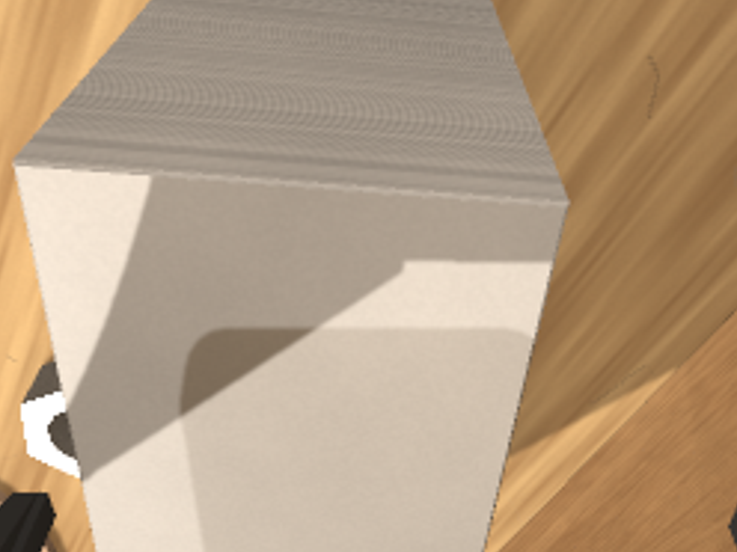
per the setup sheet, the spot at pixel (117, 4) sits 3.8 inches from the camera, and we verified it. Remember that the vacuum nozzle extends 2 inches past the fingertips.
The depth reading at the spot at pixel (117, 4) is 3.8 inches.
